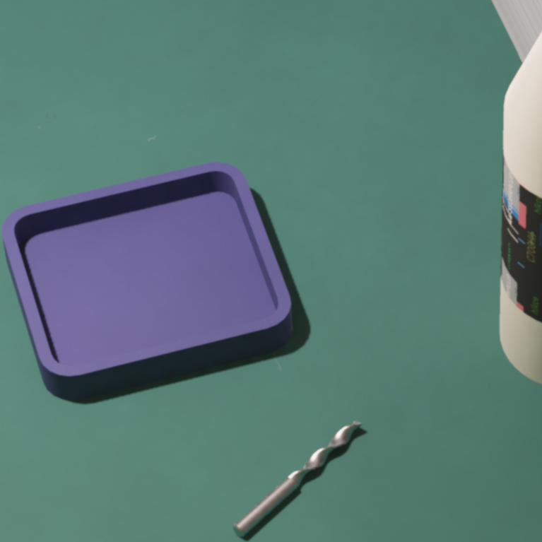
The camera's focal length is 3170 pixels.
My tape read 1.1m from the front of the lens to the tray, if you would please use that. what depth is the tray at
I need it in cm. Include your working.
Depth: about 110.0 cm (given)
Answer: 110.0 cm
